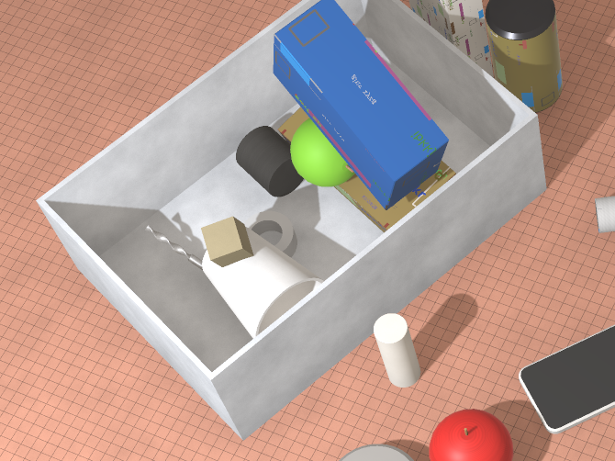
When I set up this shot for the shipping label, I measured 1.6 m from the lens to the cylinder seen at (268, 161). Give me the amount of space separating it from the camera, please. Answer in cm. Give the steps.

Depth = 160.0 cm (as stated)
There's nothing to calculate: the depth is 160.0 cm.
